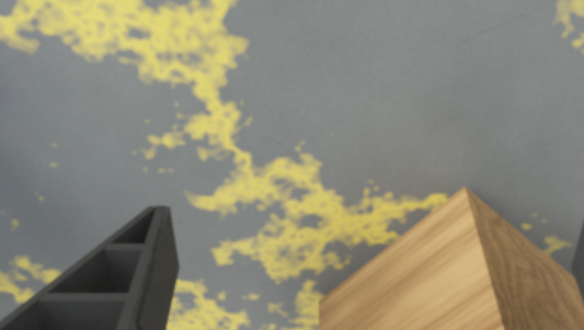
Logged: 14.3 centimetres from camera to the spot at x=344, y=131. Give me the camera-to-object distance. 14.3 centimetres
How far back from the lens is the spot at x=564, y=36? 13 centimetres
